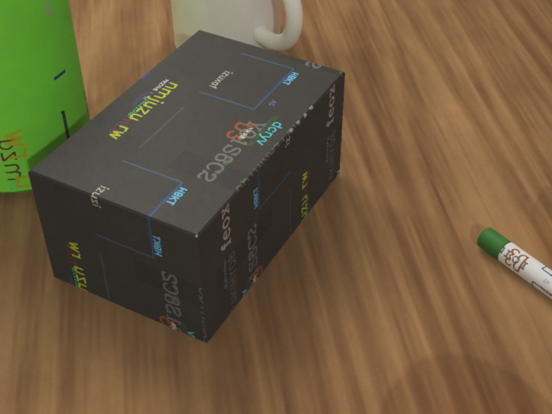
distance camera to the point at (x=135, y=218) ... 0.347 metres
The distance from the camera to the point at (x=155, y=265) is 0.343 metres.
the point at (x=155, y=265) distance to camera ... 0.343 metres
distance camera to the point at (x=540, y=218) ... 0.415 metres
